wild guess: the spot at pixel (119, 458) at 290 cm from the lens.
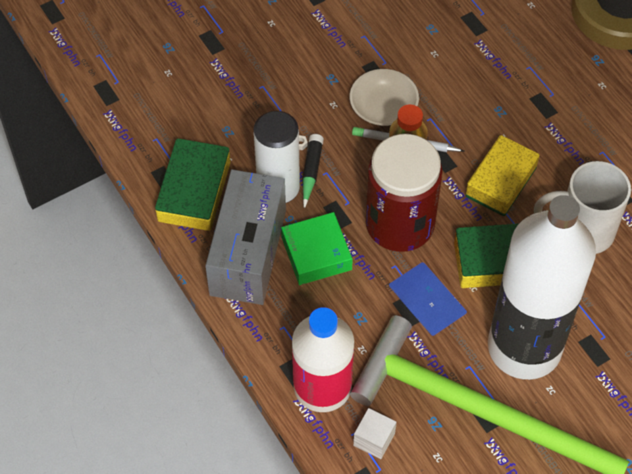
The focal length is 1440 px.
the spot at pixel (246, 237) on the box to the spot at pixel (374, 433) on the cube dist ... 27 cm
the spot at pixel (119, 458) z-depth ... 247 cm
